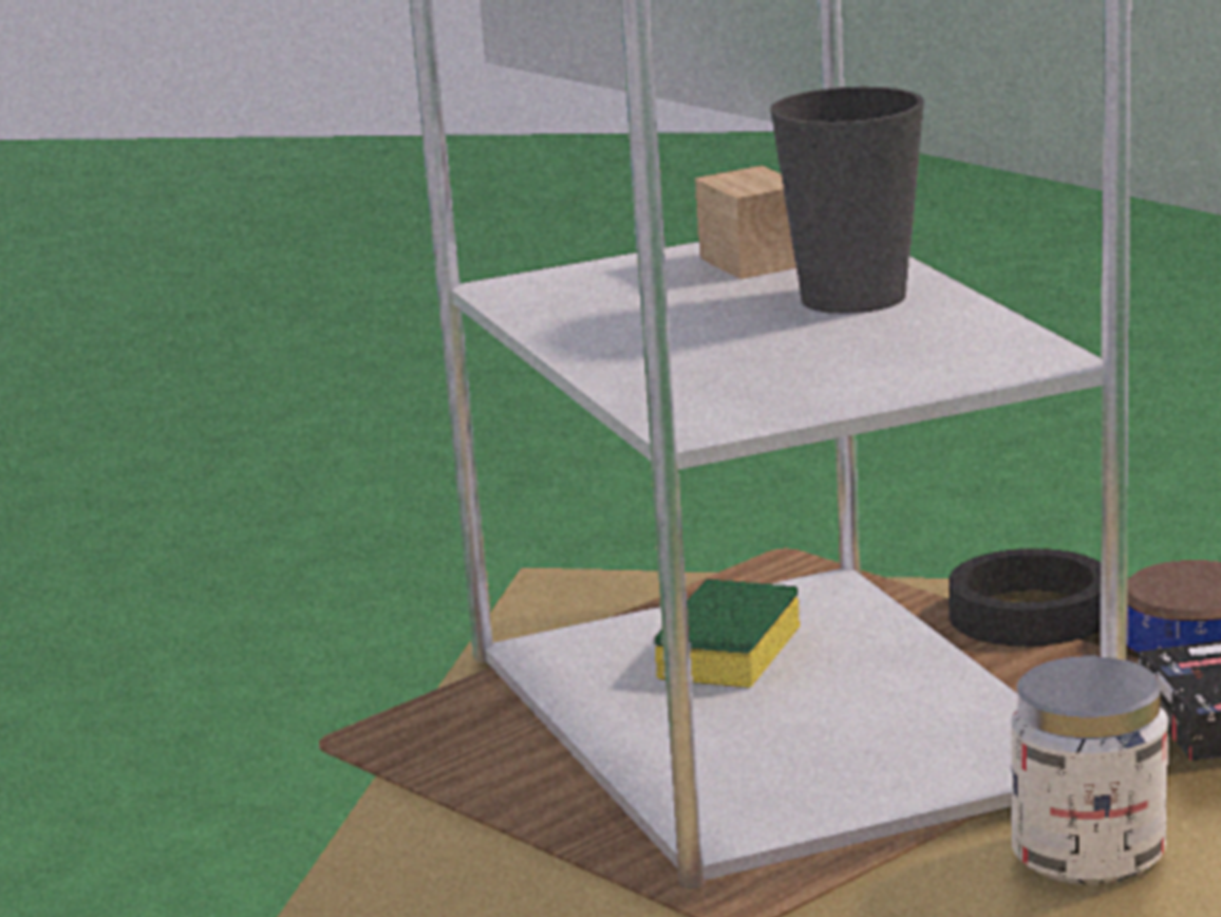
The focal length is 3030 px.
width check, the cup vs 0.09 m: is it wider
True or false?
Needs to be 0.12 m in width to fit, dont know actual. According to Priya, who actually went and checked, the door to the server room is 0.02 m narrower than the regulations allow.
False.
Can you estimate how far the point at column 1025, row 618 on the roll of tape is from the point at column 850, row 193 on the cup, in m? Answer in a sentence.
In the real scene, the point at column 850, row 193 on the cup and the point at column 1025, row 618 on the roll of tape are separated by 0.31 m, point to point.
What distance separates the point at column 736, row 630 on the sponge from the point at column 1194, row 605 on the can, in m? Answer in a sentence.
The segment joining the point at column 736, row 630 on the sponge and the point at column 1194, row 605 on the can has a length of 0.26 m.
